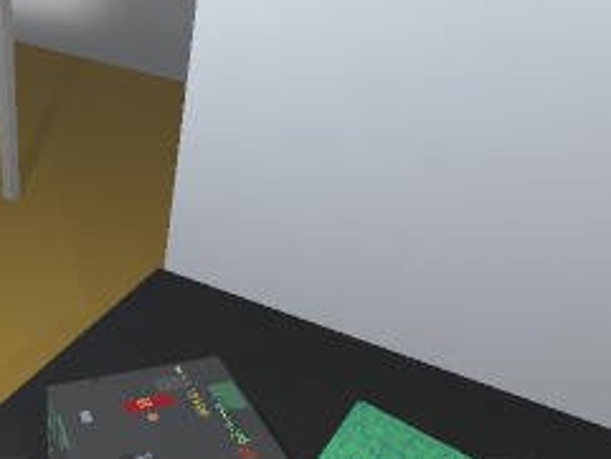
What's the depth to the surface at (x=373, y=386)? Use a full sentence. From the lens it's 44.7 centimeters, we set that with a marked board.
The distance from the camera to the surface at (x=373, y=386) is 44.7 centimeters.

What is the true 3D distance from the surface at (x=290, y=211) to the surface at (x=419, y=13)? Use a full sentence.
Going straight from the surface at (x=290, y=211) to the surface at (x=419, y=13) covers 18.6 centimeters.

